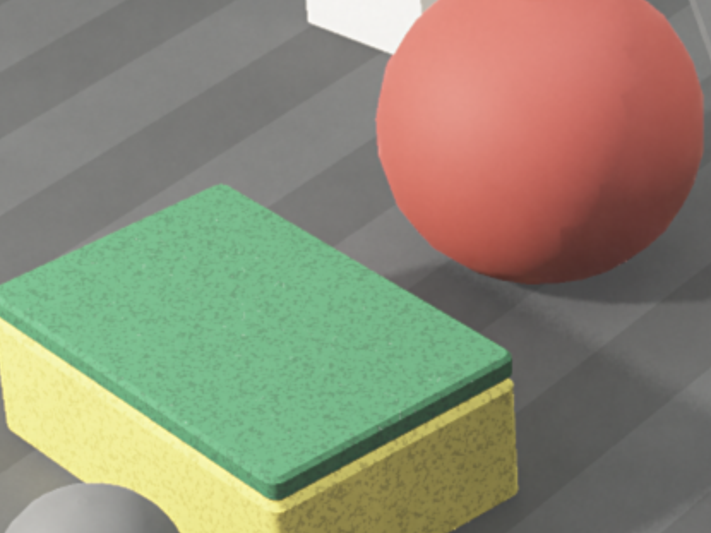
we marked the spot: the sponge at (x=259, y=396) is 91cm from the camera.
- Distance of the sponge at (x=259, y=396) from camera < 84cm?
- no
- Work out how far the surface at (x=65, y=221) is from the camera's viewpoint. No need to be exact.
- approximately 109cm
